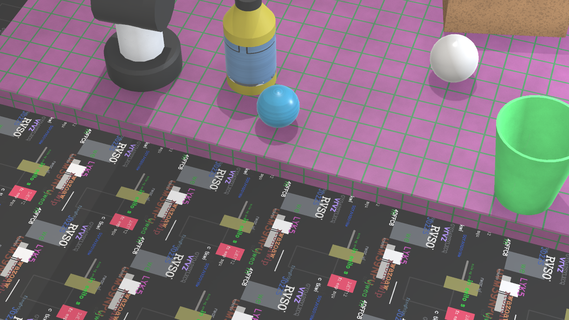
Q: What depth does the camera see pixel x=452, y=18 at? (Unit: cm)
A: I'd say 123.3 centimeters.
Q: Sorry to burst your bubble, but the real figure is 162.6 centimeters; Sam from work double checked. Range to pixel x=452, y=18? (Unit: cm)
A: I'll go with the given 162.6 centimeters.
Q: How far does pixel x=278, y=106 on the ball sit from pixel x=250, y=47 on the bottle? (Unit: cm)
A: Straight line: 9.9 centimeters.
